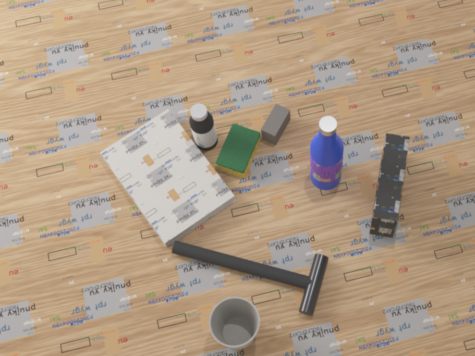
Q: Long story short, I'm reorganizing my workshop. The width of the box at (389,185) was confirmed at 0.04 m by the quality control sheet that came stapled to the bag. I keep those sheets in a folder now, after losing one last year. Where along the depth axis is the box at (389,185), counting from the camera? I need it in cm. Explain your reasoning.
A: True span = 4.0 cm (as stated)
Endpoints: (377, 183), (402, 187)
Apparent span = sqrt((402 - 377)^2 + (187 - 183)^2) = 25 px
Focal length: about 830 px
Distance = focal length * true span / apparent span = 830 * 4.0 / 25 = 132.8 cm
